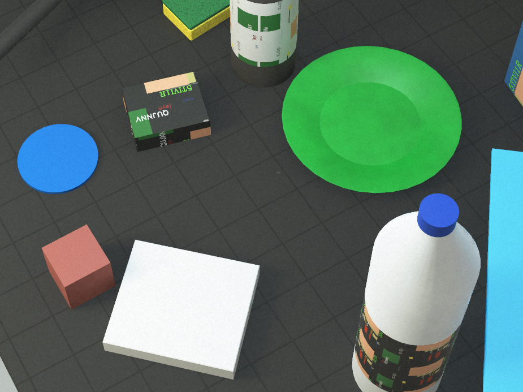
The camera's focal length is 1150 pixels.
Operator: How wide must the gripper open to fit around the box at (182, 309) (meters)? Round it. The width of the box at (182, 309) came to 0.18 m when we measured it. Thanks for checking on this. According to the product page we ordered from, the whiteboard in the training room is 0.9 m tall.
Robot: 0.18
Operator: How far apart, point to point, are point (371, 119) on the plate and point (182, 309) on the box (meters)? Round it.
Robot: 0.43
